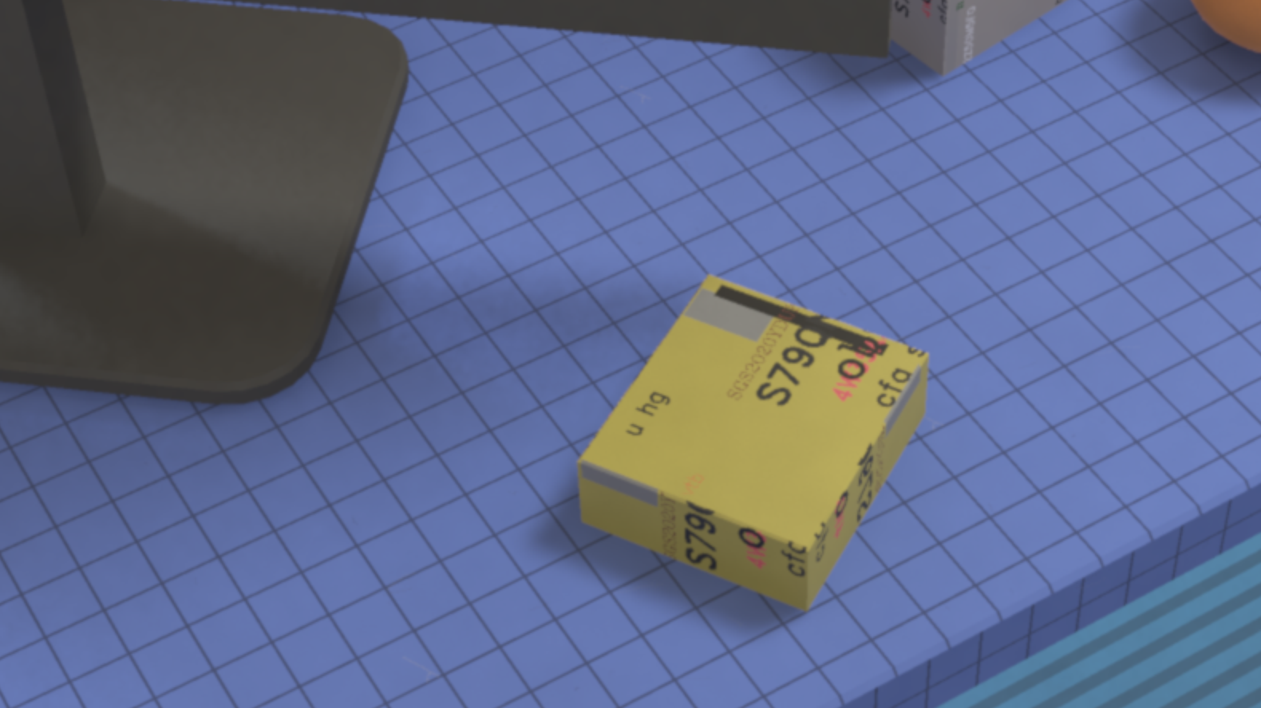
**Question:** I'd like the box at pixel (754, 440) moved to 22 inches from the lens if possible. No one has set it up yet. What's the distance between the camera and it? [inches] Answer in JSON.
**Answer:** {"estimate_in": 30.3}

